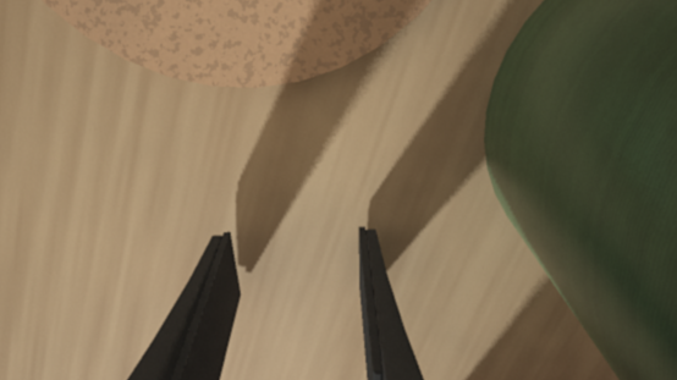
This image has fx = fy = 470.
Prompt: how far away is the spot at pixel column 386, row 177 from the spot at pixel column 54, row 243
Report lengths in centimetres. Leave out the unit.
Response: 8

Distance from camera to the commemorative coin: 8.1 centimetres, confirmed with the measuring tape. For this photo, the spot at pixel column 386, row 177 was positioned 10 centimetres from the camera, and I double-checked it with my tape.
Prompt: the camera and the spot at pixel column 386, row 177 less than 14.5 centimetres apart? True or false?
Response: True

